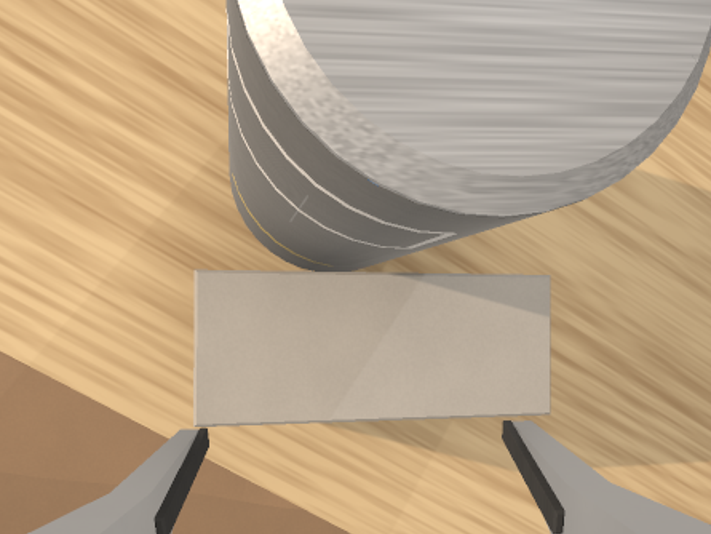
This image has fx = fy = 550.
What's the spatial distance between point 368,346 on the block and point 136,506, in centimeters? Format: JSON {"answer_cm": 6.7}
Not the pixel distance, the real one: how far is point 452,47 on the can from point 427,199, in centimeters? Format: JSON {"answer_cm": 1.7}
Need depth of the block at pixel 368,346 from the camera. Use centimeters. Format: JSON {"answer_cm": 13.4}
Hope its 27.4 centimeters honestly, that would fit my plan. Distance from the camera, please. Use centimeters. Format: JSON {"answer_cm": 13.4}
